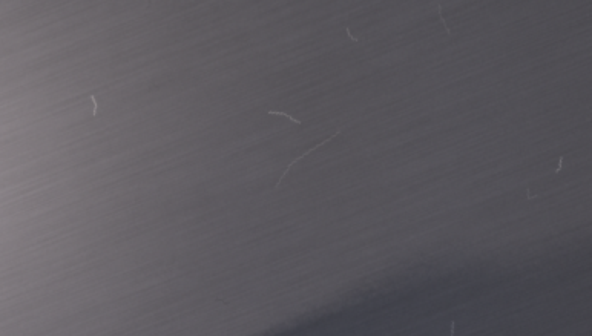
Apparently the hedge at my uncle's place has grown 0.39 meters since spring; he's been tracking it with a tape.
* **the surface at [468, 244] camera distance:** 0.179 meters.
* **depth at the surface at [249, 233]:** 0.169 meters.
